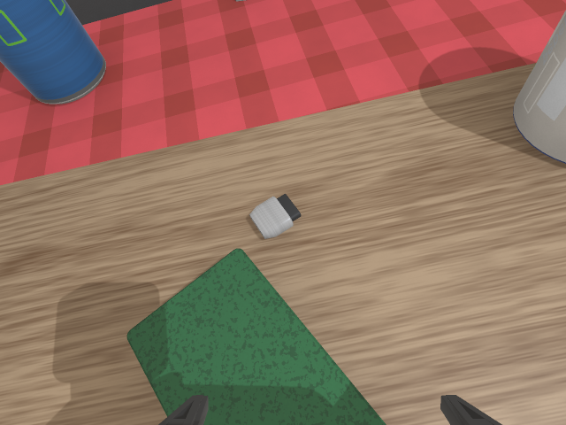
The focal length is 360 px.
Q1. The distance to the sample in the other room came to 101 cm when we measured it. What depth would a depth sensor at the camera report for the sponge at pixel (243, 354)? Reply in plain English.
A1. The distance from the camera to the sponge at pixel (243, 354) is 15.2 cm.

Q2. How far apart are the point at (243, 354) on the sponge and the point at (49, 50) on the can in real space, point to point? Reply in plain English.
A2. A string stretched from the point at (243, 354) on the sponge to the point at (49, 50) on the can would measure 25.7 cm.

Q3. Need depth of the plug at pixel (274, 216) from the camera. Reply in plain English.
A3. The range from the camera to the plug at pixel (274, 216) is 20.3 cm.

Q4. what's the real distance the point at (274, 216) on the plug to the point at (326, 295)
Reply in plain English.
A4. The direct distance between the point at (274, 216) on the plug and the point at (326, 295) works out to 5.2 cm.

